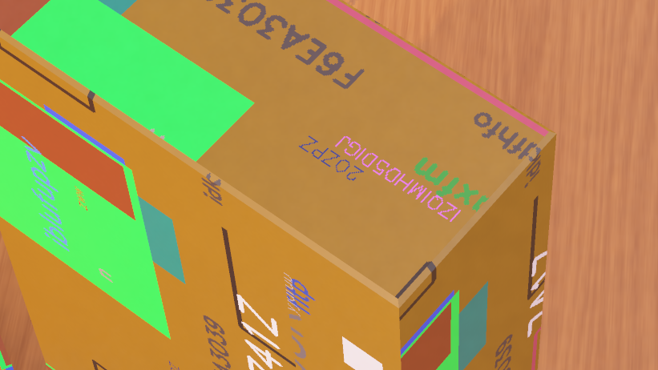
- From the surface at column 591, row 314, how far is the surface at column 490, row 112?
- about 7.5 inches
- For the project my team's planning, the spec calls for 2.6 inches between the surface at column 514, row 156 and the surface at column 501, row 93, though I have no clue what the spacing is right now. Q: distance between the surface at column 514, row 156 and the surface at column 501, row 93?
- about 8.8 inches
